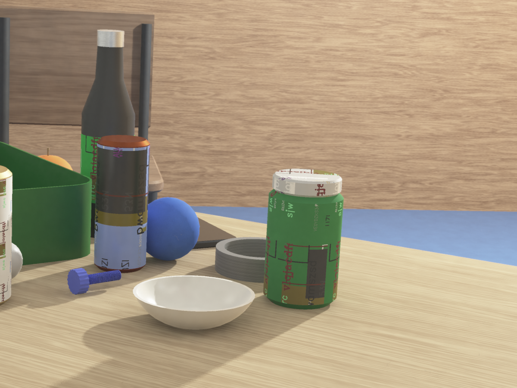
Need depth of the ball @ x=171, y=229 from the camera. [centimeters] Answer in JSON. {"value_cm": 117}
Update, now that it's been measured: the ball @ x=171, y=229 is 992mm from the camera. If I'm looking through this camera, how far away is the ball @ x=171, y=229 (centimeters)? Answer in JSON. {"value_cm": 99.2}
